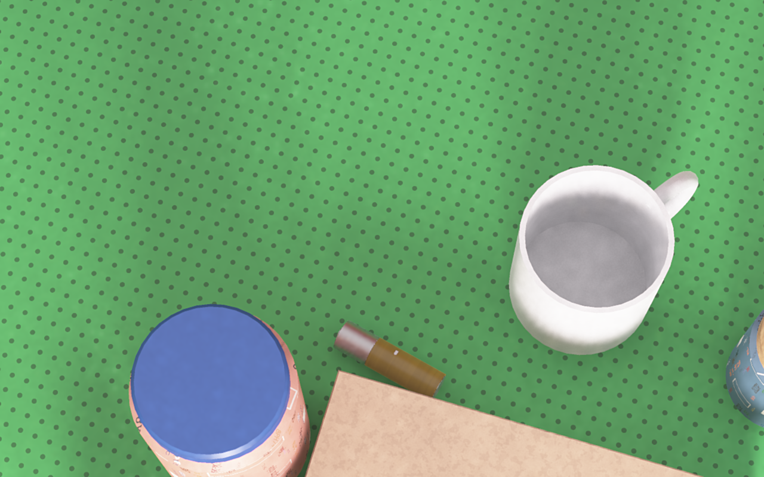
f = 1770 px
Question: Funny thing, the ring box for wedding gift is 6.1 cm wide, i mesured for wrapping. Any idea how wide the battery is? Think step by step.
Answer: Distance ≈ 101.5 cm
Opposite edges: (381, 374), (396, 347)
Size in the image = √((396 − 381)² + (374 − 347)²) = 31 px
Physical size = distance × size in the image / focal length = 101.5 × 31 / 1770 = 1.8 cm
